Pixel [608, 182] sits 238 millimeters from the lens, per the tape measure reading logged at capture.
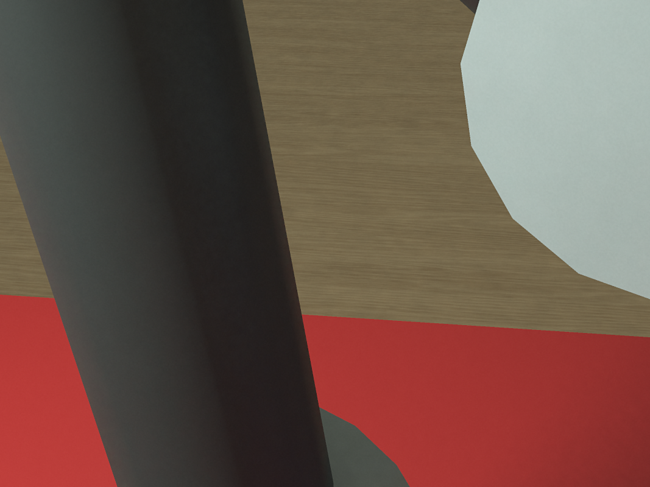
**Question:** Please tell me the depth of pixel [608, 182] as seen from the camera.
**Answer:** 238 millimeters.

